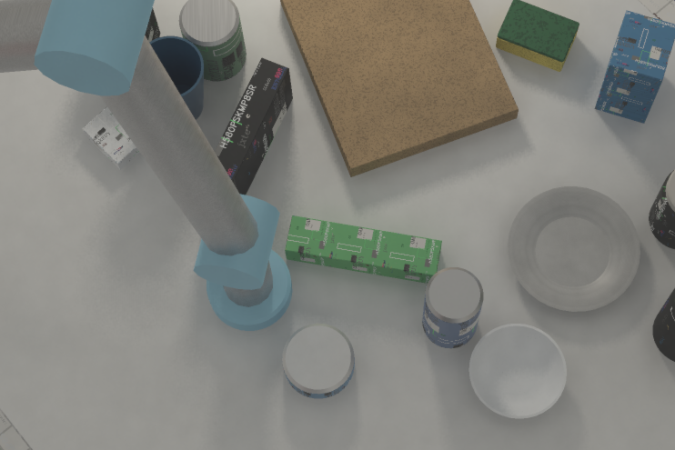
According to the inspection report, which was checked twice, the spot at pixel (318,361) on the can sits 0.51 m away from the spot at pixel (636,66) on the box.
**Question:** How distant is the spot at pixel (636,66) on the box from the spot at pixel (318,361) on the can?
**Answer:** 0.51 m

